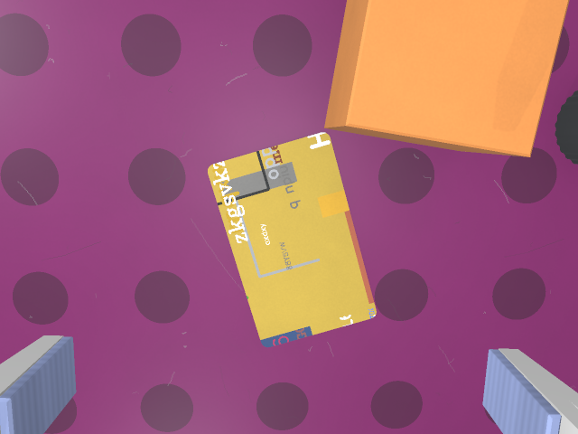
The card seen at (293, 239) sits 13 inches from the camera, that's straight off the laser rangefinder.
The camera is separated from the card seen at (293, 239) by 13 inches.
